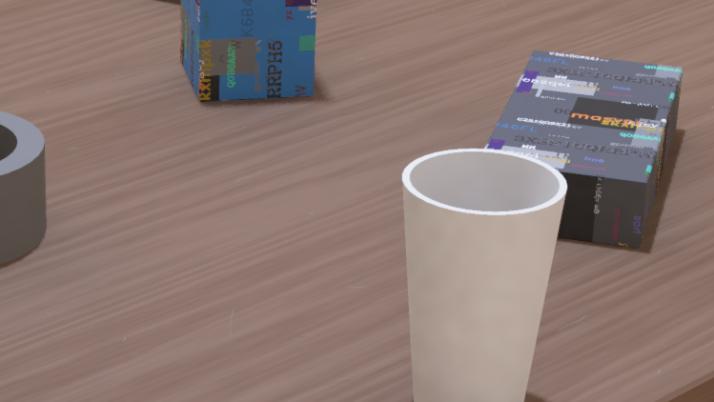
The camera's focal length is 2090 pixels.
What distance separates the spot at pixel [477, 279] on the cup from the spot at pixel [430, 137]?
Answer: about 347 mm
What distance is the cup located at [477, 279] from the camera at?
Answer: about 872 mm
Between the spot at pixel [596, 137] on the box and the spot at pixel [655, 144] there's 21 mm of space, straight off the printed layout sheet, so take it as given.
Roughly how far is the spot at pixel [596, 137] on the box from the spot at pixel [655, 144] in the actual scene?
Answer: 21 mm
